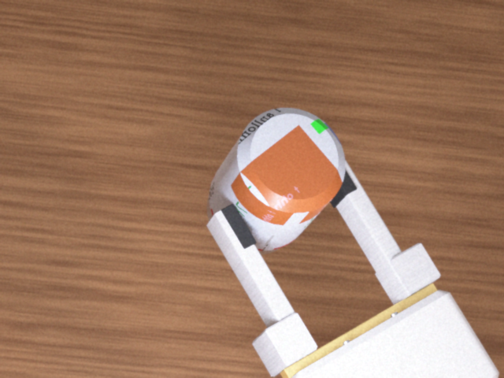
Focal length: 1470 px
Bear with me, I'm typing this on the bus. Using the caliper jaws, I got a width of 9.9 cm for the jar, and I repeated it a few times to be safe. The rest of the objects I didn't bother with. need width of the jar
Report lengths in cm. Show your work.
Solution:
Actual span = 9.9 cm, as given
There's nothing to calculate: the width is 9.9 cm.
